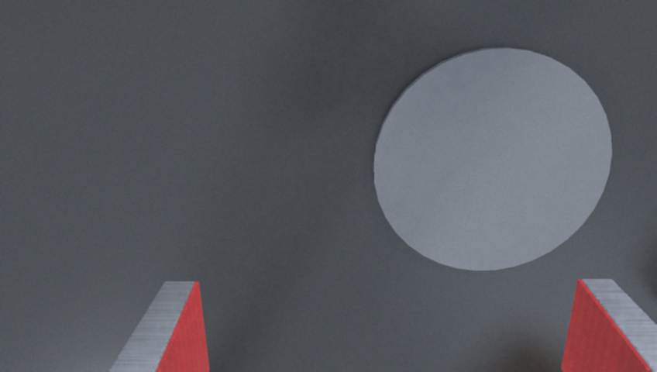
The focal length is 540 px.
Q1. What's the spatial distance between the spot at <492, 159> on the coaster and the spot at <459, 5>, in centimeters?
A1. Approx. 6 centimeters

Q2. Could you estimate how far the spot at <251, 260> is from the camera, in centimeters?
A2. Approx. 24.1 centimeters

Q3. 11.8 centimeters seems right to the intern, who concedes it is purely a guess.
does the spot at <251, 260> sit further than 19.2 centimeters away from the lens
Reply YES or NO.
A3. YES

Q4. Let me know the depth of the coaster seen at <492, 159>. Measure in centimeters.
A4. Approx. 21.6 centimeters

